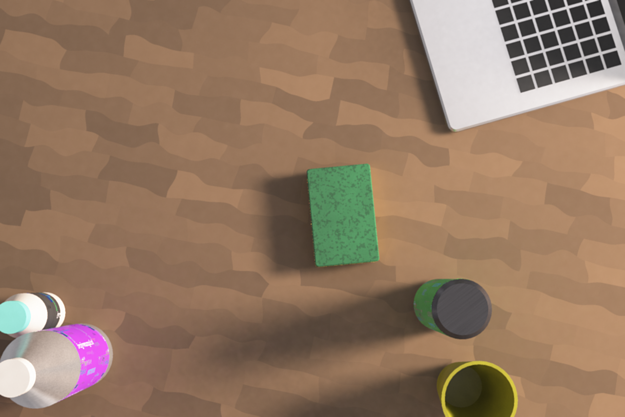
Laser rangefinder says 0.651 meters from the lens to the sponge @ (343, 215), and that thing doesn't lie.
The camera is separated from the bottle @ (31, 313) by 0.601 meters.
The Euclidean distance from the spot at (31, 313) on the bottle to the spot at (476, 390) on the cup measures 0.359 meters.
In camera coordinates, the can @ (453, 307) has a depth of 0.56 meters.
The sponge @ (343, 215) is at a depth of 0.651 meters.
